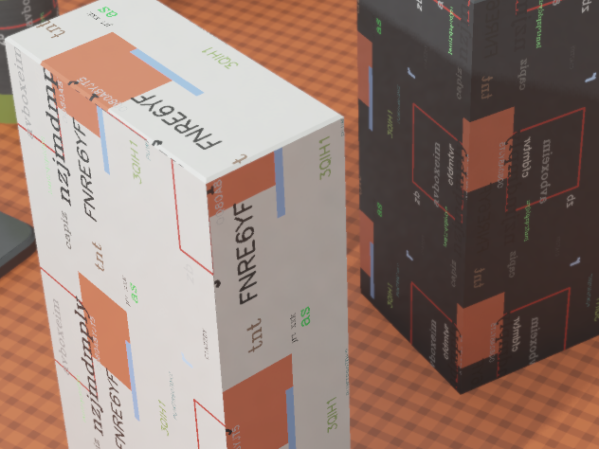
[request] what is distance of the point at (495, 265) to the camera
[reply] 56 cm
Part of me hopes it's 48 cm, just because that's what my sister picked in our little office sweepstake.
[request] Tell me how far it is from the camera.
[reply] 56 cm
